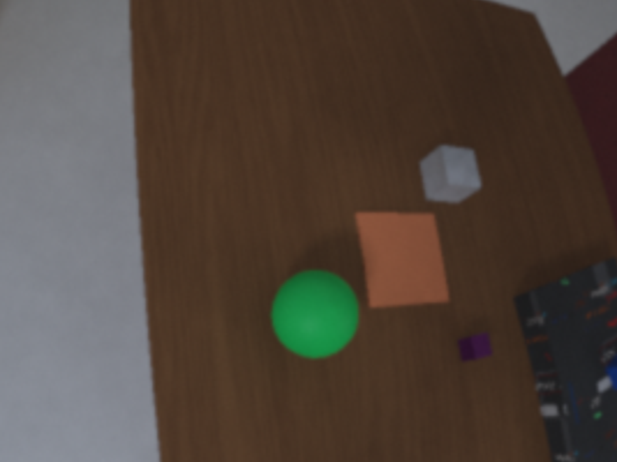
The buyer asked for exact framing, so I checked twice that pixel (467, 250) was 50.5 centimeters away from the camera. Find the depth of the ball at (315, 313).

about 35.8 centimeters

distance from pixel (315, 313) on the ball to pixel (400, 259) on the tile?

about 14 centimeters

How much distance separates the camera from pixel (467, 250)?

50.5 centimeters

